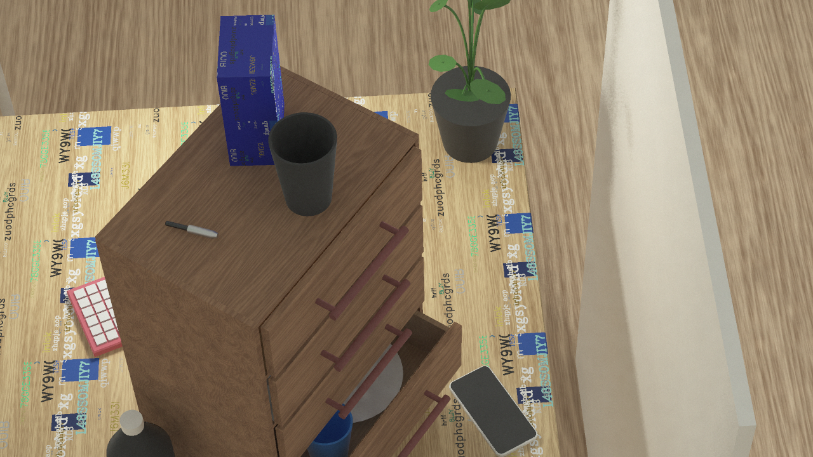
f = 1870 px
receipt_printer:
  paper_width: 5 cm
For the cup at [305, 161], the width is 7 cm.
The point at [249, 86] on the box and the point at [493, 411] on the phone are 78 cm apart.
